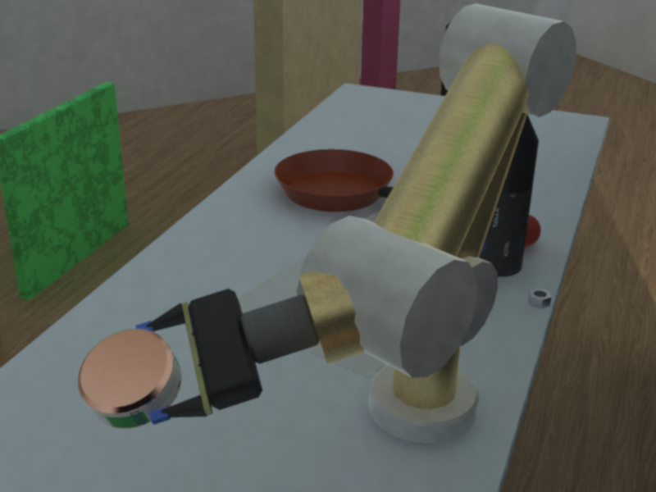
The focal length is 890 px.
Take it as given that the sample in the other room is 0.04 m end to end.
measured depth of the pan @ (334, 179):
1.86 m
